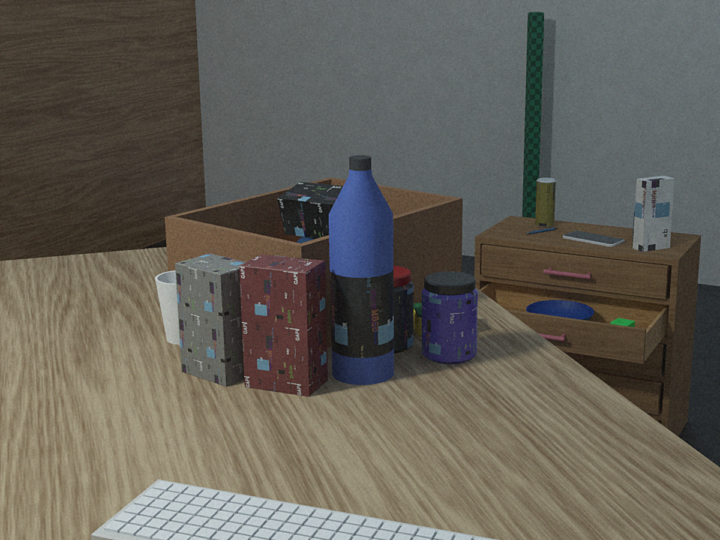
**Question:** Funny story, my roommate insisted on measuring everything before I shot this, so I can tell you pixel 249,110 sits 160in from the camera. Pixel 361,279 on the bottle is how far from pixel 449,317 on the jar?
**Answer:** approx. 5in

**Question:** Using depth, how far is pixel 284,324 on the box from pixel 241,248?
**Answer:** approx. 7.2in

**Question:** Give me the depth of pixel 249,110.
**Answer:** 160in

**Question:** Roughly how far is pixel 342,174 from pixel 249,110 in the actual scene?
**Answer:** approx. 17.1in

